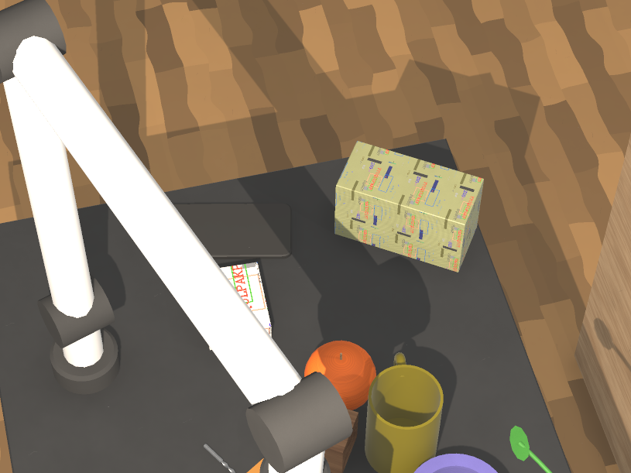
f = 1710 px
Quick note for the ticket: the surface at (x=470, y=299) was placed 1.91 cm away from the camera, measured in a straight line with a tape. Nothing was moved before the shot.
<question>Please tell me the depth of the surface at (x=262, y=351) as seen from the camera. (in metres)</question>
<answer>1.29 m</answer>
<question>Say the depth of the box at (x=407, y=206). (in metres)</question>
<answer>1.87 m</answer>
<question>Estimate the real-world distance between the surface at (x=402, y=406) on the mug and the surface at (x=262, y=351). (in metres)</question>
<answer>0.53 m</answer>
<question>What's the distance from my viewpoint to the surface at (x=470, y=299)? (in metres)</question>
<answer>Roughly 1.91 m. The 1.91 cm figure must have the wrong number or unit.</answer>
